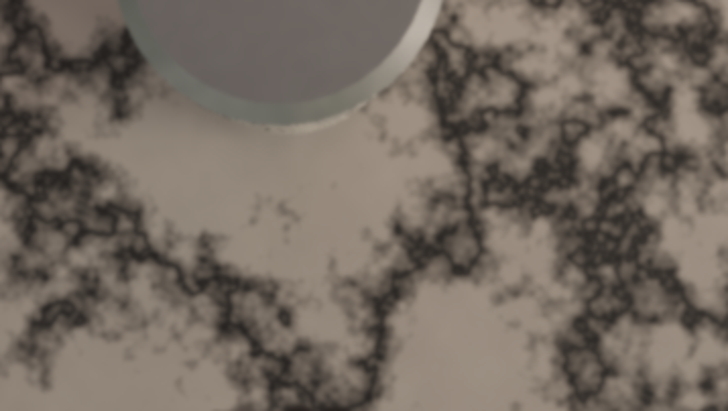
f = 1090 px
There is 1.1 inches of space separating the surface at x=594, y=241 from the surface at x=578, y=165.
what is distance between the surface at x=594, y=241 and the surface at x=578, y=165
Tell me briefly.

1.1 inches

